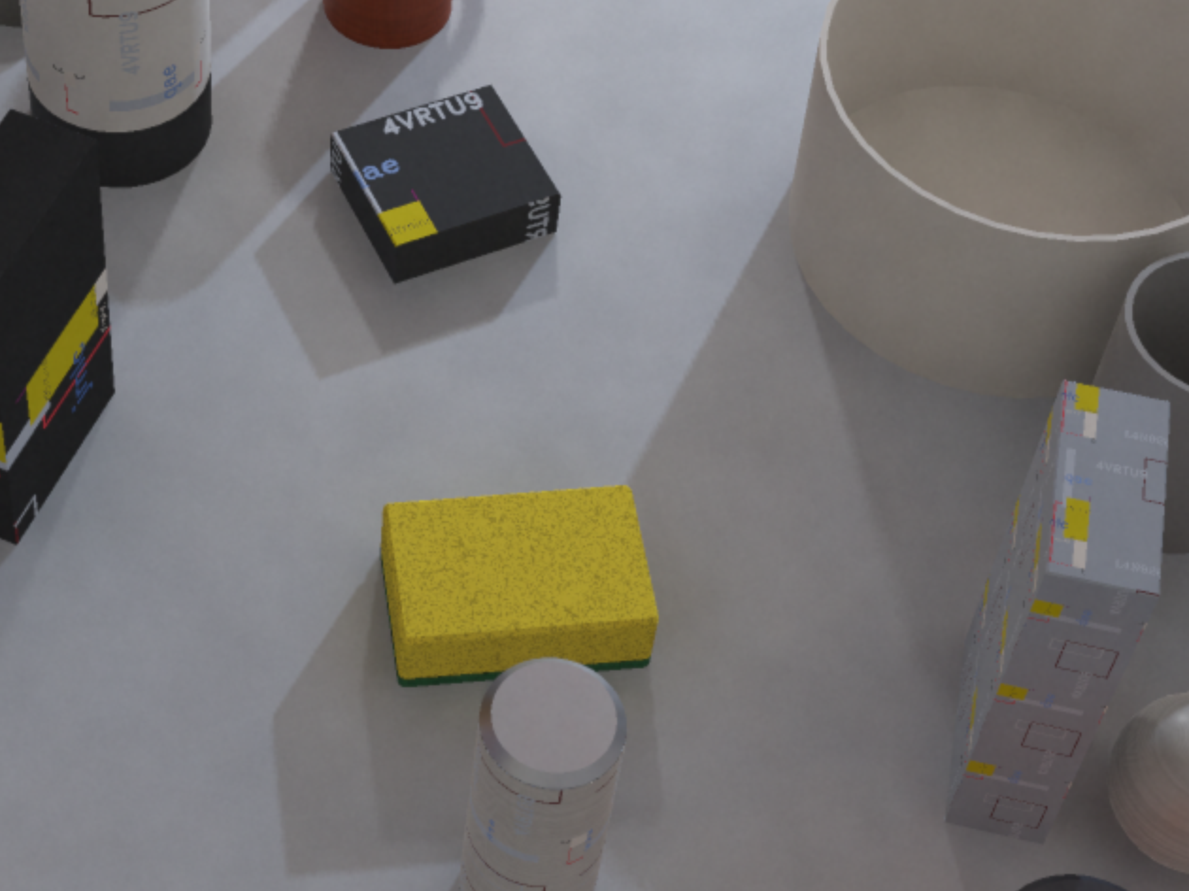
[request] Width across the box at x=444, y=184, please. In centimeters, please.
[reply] 9.1
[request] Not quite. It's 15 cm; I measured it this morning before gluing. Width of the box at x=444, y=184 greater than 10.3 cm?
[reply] yes
